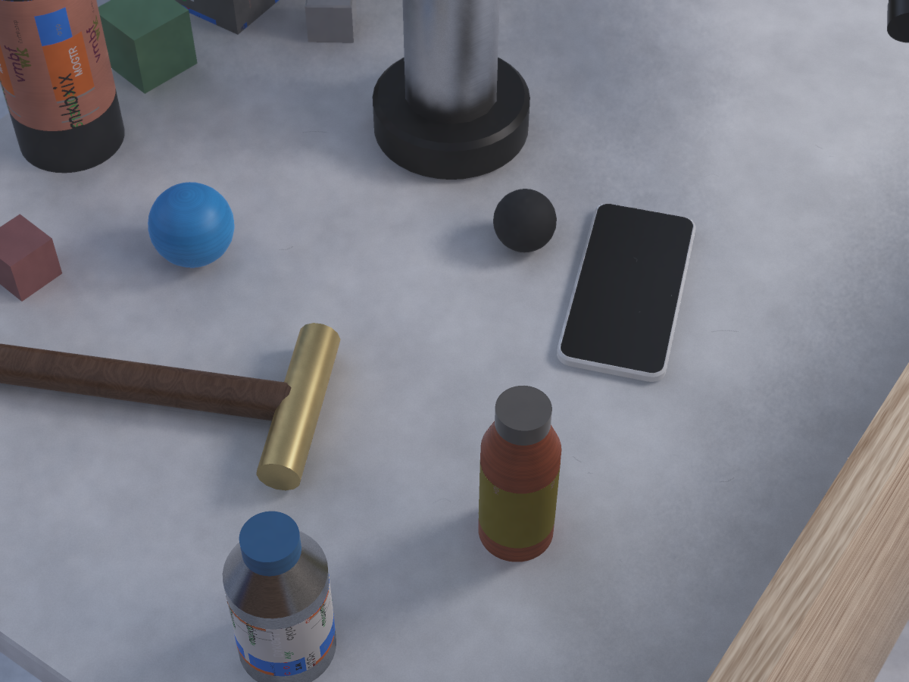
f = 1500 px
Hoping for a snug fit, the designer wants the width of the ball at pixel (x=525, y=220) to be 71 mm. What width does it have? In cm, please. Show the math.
Depth ≈ 99.8 cm
Edge pixels: (493, 220), (556, 220)
Size in pixels = 556 - 493 = 63 px
Real size = depth × size in pixels / focal length = 99.8 × 63 / 1500 = 4.2 cm
